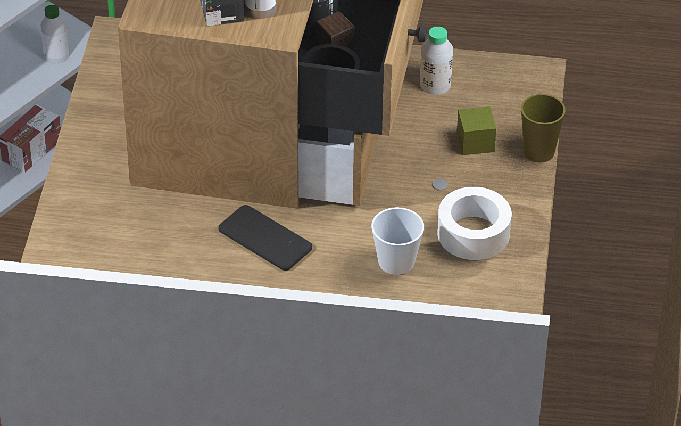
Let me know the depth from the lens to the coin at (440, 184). Roughly 3.9 meters
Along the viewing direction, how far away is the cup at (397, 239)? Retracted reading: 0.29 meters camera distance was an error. Roughly 3.79 meters
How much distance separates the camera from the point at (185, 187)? Roughly 3.88 meters
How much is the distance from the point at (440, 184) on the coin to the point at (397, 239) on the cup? Roughly 0.16 meters
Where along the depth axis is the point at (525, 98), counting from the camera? Roughly 4.05 meters
